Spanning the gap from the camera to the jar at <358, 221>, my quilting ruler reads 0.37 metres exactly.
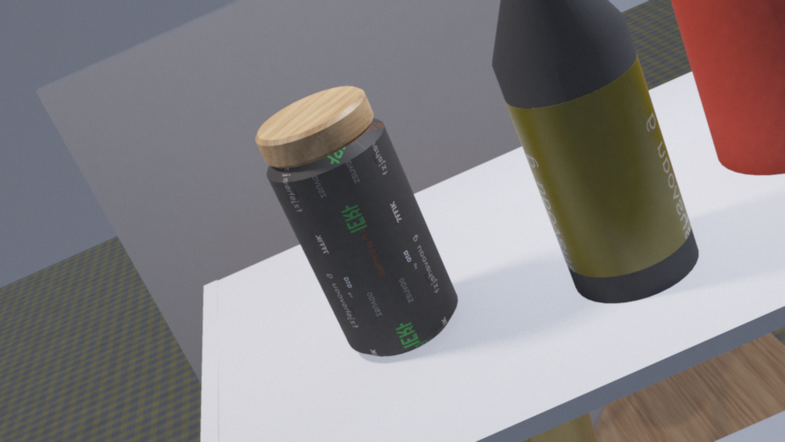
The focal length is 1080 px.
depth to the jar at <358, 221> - 0.37 metres
